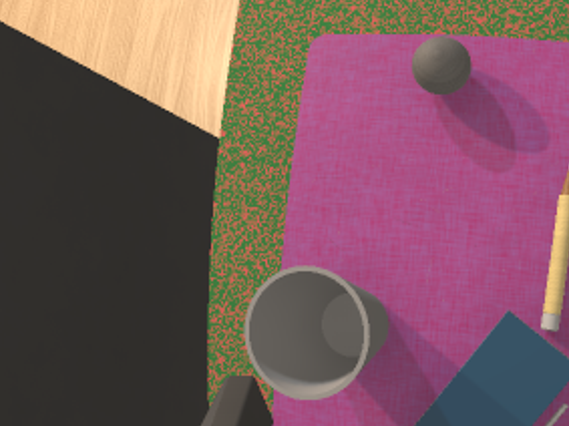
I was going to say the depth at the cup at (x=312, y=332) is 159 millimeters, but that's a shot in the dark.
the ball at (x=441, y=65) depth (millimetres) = 379
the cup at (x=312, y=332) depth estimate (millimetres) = 407
